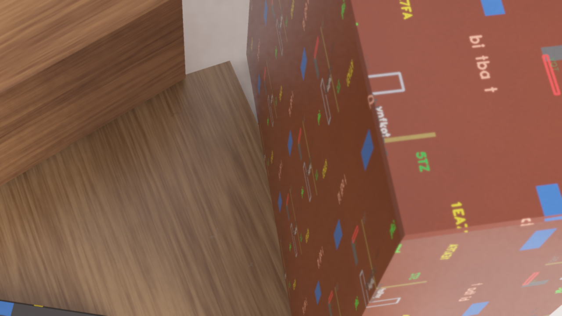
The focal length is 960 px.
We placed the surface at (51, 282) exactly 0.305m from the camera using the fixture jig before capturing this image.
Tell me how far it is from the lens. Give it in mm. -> 305mm
